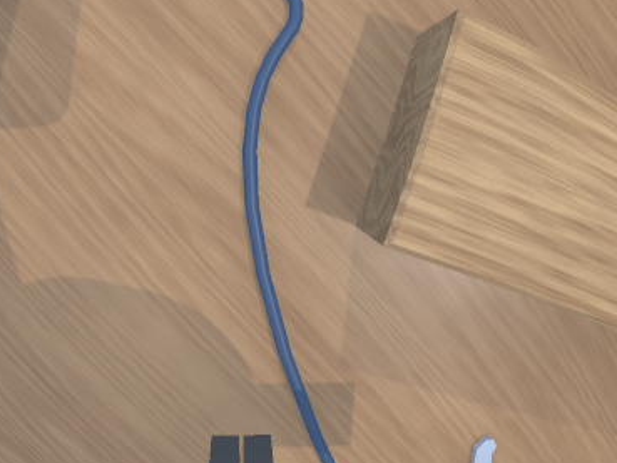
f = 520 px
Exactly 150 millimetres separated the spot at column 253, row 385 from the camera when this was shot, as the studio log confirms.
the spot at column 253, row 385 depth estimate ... 150 millimetres.
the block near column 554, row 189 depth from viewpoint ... 115 millimetres.
